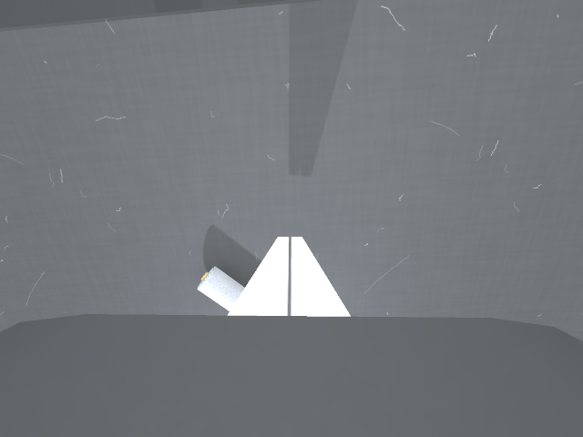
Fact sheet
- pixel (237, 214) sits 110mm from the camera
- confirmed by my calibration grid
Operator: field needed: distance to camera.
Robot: 110mm.
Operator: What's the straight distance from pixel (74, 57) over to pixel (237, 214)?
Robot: About 88mm.
